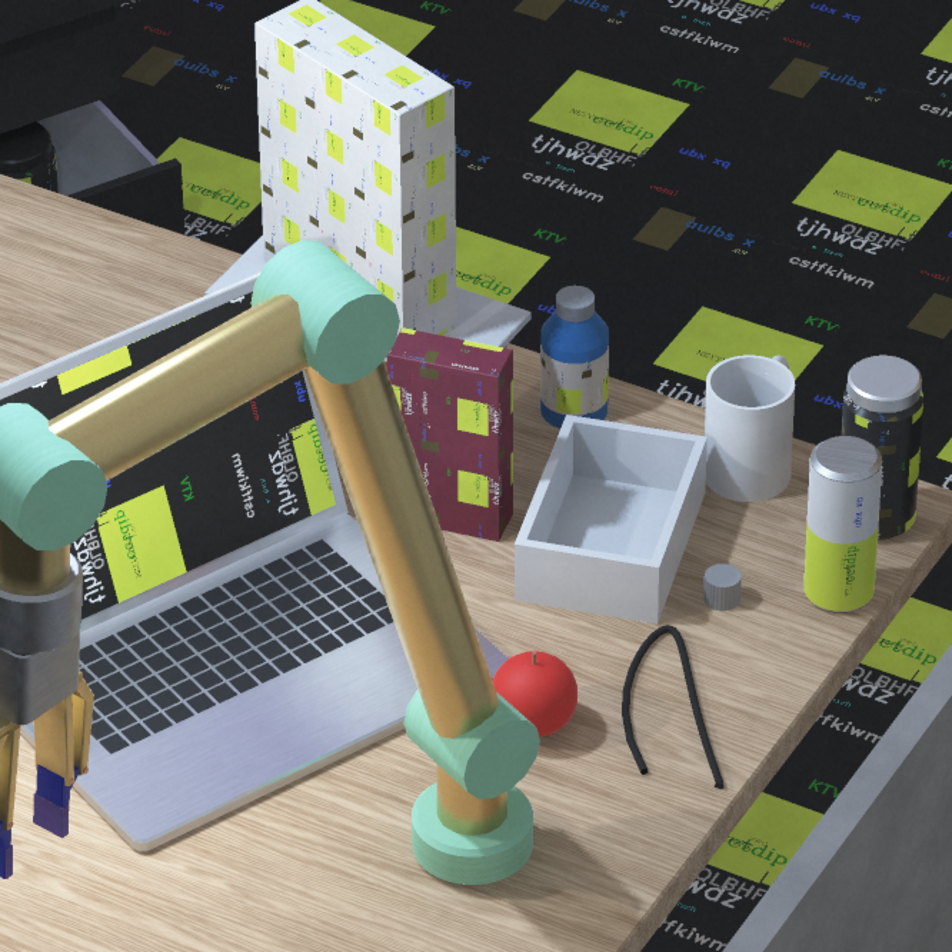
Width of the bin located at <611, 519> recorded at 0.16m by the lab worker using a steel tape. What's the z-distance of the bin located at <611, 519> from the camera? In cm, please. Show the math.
True size ≈ 16.0 cm (as stated)
Edges: (531, 505), (689, 531)
Apparent size = √((689 − 531)² + (531 − 505)²) = 160 px
Focal length ≈ 5090 px
Depth = focal length × true size ÷ apparent size = 5090 × 16.0 ÷ 160 = 509.0 cm
